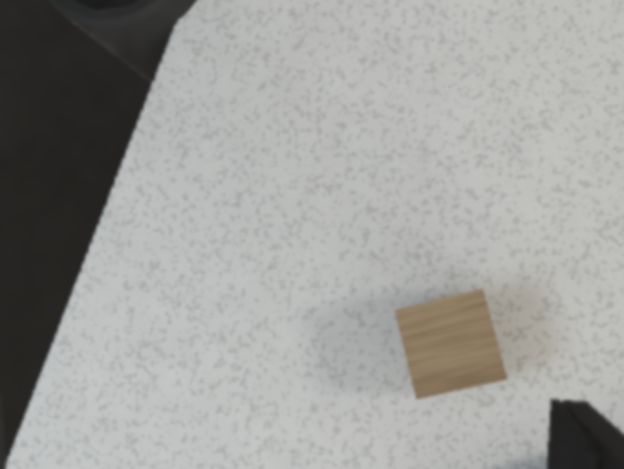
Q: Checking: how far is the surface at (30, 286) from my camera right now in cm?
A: The surface at (30, 286) sits about 67.4 cm away.
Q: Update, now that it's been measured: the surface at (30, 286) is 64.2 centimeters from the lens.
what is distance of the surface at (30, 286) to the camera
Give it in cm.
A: The stated value is 64.2 cm.
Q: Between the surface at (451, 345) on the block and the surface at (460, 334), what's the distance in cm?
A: Straight line: 0.5 cm.
